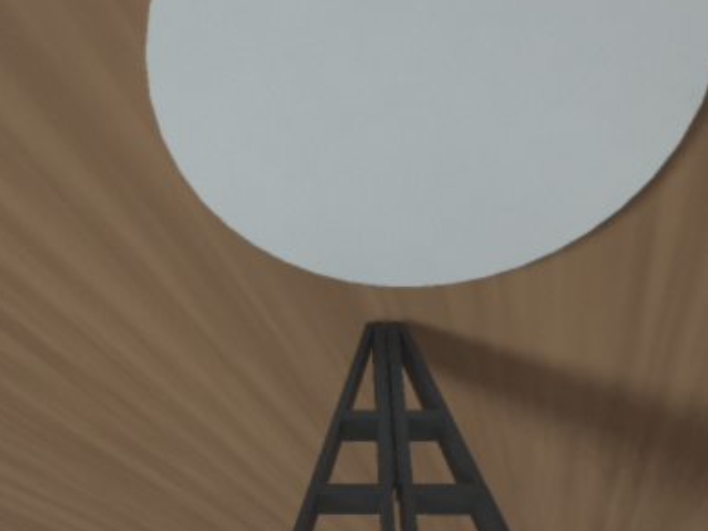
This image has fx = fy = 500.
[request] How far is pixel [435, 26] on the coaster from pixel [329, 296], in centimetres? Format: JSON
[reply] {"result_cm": 7}
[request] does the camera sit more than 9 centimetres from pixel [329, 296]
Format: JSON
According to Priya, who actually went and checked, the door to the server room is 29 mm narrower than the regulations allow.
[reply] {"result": true}
